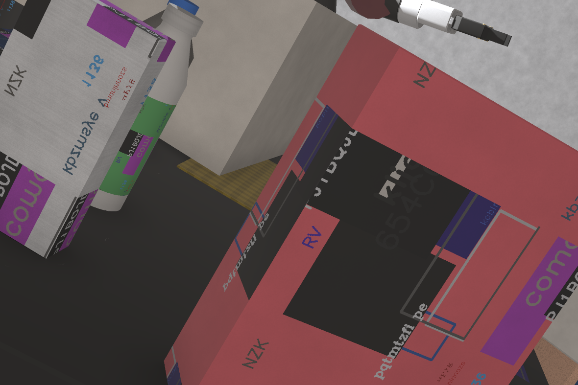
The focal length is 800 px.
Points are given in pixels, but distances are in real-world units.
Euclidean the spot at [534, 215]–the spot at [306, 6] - 50.1 cm.
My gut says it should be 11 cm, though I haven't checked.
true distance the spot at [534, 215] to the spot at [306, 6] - 50.1 cm.
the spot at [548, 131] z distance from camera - 408.5 cm.
